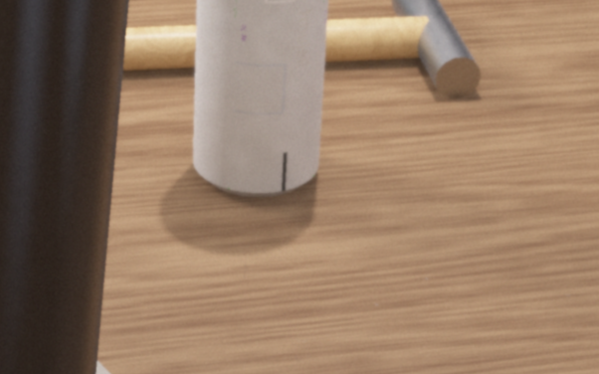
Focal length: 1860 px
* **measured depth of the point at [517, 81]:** 1.096 meters
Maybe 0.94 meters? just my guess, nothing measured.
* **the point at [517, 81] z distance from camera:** 1.096 meters
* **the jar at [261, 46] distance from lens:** 0.915 meters
